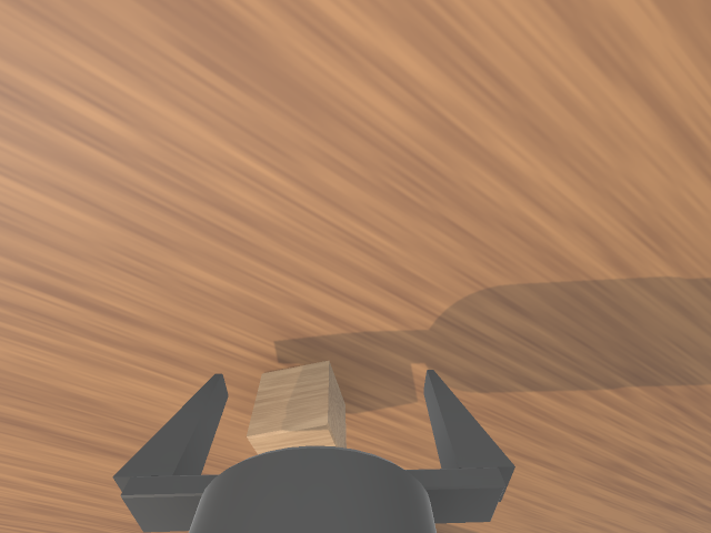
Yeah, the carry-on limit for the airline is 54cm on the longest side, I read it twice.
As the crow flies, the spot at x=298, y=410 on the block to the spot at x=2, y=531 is 28.3cm.
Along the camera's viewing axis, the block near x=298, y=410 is 14.5cm out.
